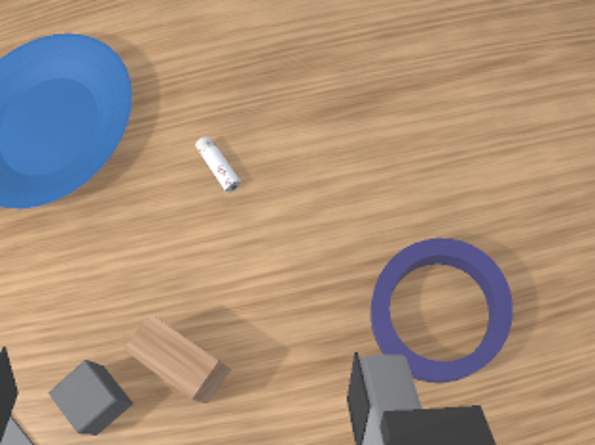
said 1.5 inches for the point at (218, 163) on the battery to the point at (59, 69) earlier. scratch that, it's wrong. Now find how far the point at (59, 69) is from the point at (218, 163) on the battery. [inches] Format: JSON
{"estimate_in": 7.8}
